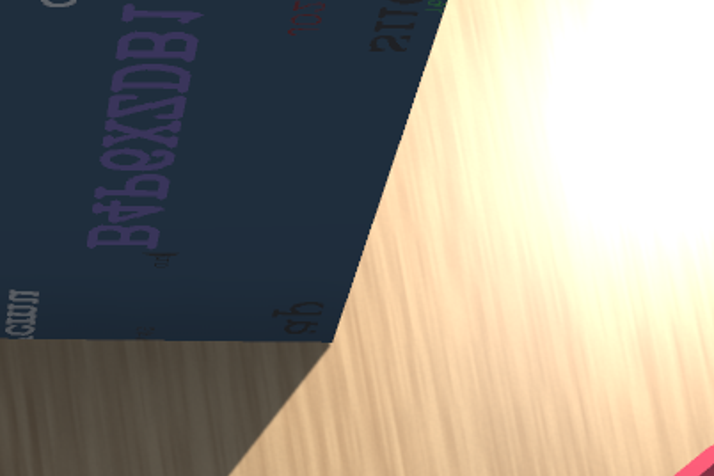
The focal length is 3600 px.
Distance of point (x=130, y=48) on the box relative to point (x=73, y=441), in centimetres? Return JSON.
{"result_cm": 12.6}

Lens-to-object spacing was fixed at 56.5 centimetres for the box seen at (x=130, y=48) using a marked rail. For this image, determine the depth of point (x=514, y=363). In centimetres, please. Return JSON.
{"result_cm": 68.8}

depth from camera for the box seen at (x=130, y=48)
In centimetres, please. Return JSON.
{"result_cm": 56.5}

